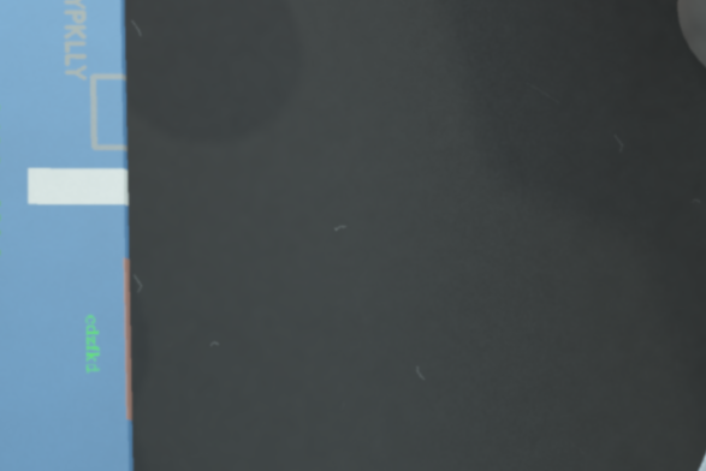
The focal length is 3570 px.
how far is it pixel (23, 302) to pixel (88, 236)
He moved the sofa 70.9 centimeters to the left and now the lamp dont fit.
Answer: Estimated: 1.9 centimeters.
